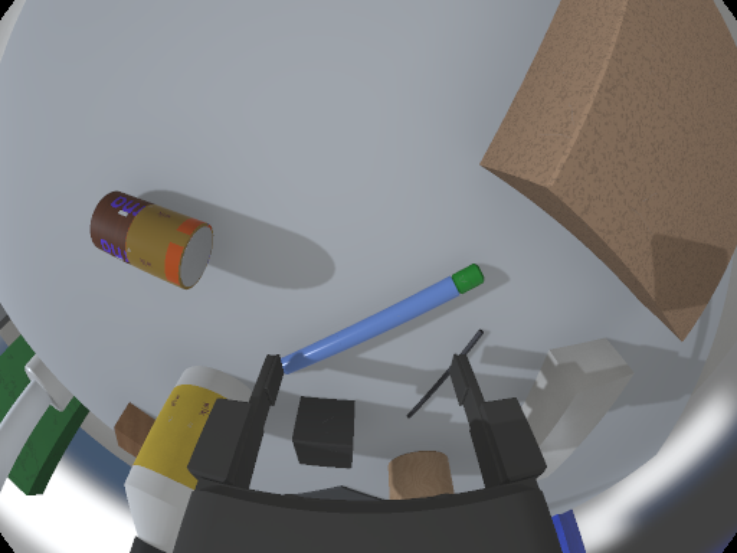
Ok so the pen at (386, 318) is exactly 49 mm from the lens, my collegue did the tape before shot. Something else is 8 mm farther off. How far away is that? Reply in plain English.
It works out to 57 mm.
